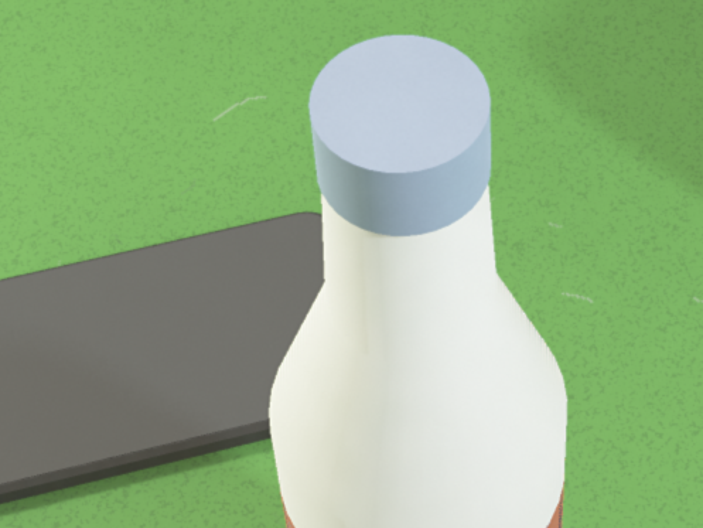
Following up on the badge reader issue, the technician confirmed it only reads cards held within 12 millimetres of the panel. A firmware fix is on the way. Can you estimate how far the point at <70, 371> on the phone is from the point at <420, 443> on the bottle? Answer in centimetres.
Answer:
21.8 cm
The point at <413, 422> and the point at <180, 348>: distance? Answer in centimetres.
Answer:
21.2 cm
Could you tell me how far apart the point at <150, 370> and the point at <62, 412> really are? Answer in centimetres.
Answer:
2.6 cm
